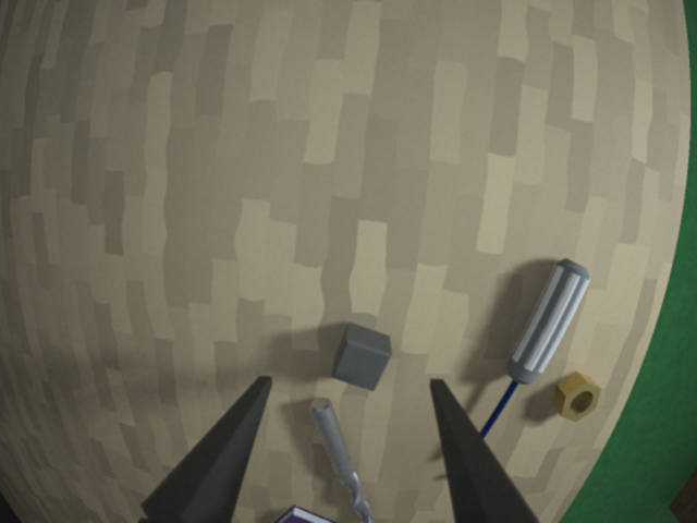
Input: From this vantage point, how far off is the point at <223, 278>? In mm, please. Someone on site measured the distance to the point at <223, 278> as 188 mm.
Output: The depth is 188 mm.
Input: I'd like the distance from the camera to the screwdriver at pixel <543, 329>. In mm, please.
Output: It's 167 mm away.
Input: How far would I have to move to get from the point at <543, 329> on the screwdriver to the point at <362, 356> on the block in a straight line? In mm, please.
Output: It comes to 96 mm.
